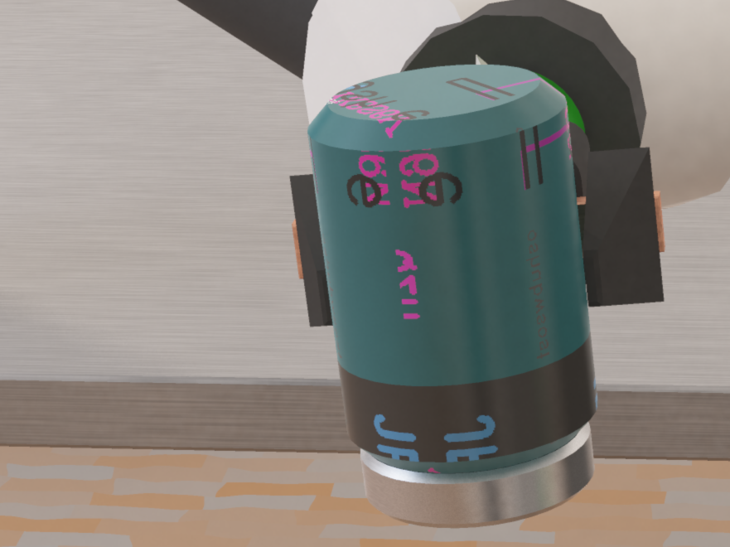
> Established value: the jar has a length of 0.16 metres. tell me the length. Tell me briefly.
0.16 metres.
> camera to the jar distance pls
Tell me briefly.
0.93 metres.
